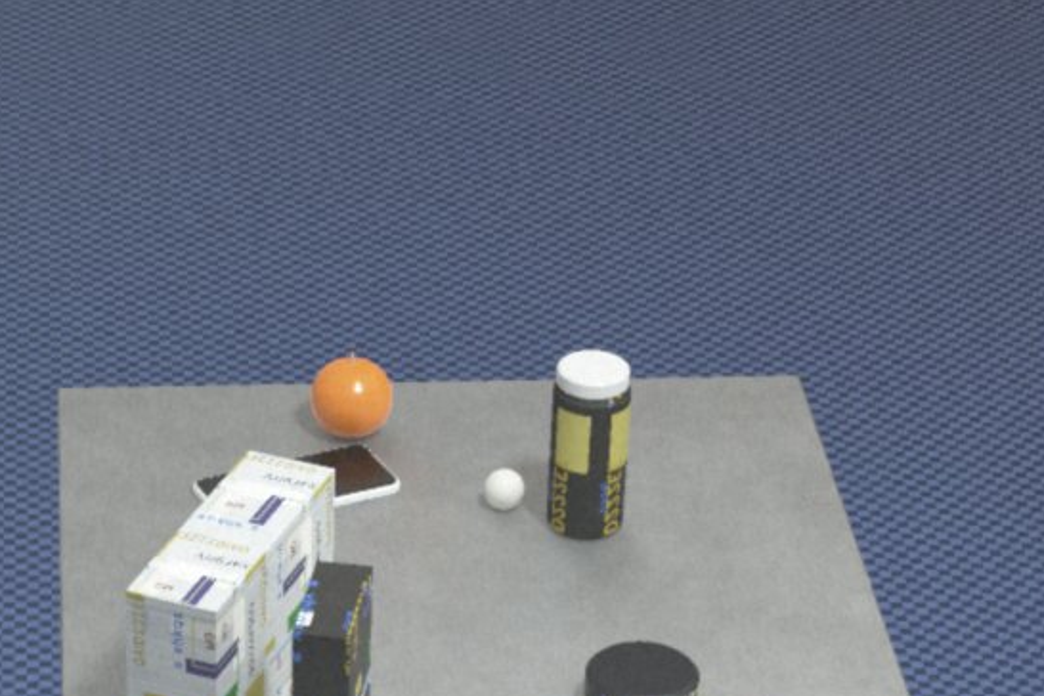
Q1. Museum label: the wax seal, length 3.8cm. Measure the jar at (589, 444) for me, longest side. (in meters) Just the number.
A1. 0.15

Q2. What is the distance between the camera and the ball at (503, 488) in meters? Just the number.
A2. 3.05

